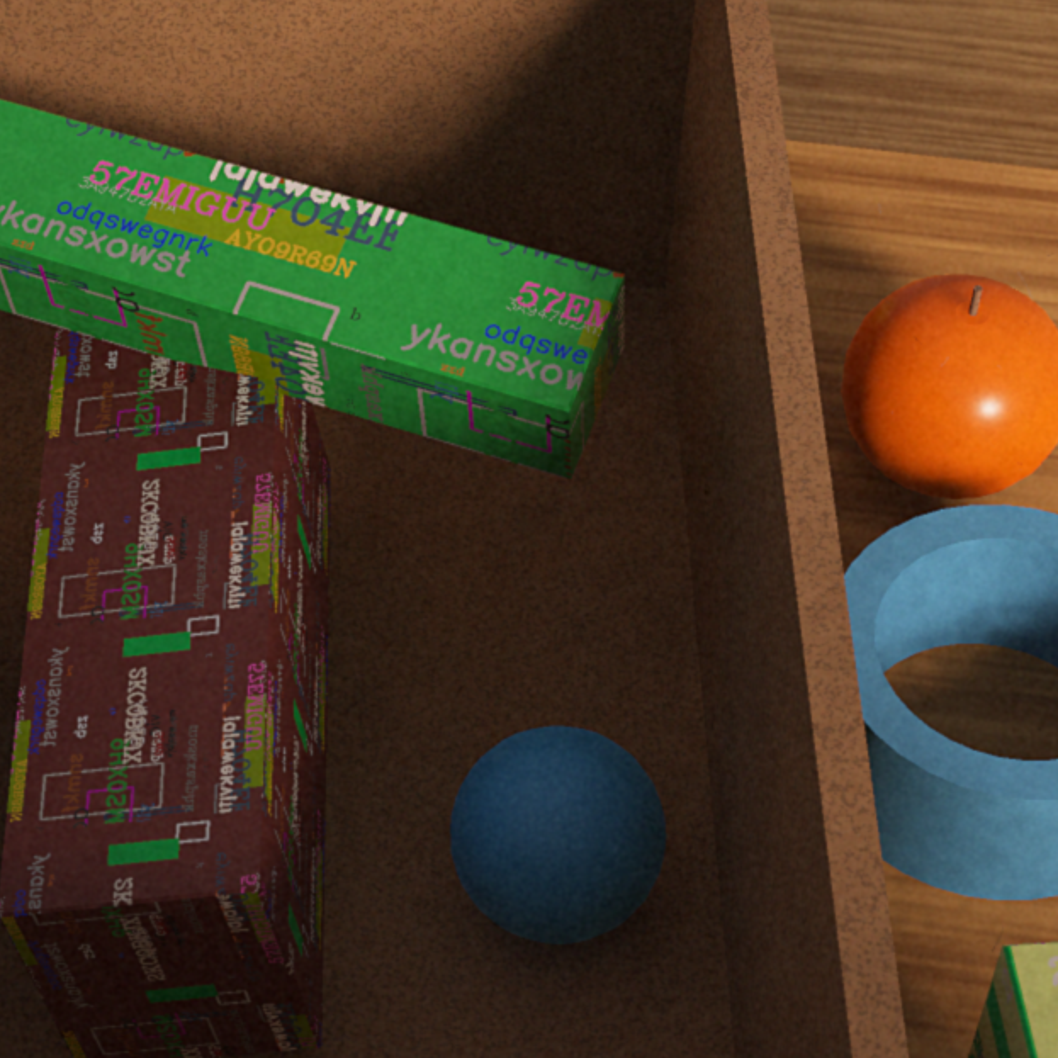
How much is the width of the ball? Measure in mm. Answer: 55 millimetres.
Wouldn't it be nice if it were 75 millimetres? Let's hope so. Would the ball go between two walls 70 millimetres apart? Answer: Yes.
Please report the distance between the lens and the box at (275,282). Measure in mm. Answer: 761 millimetres.
